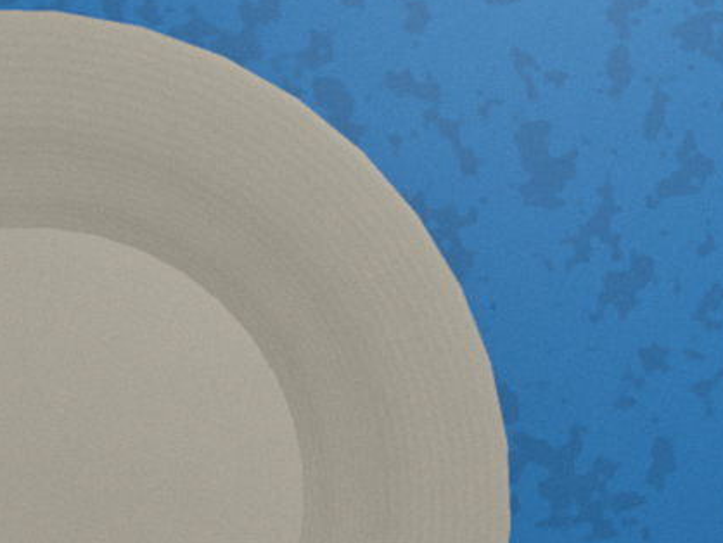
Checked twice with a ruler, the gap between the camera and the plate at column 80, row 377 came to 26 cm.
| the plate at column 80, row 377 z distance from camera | 26 cm |
